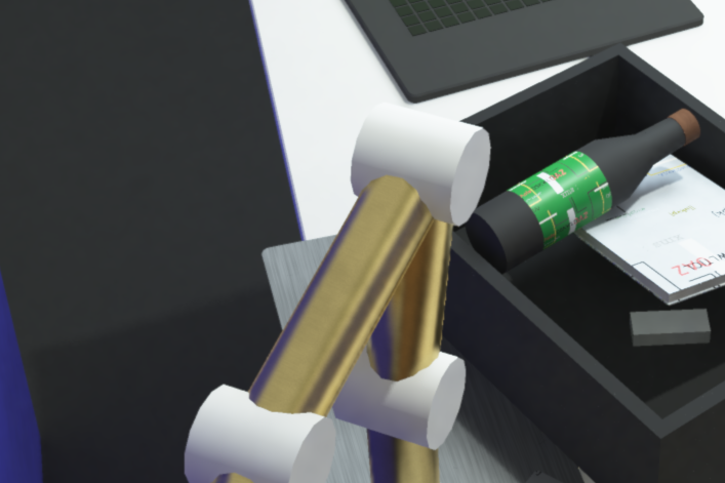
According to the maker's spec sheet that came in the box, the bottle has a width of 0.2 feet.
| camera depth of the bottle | 5.5 feet. |
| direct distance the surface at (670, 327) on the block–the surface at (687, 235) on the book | 0.3 feet. |
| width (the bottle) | 0.2 feet. |
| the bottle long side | 0.8 feet. |
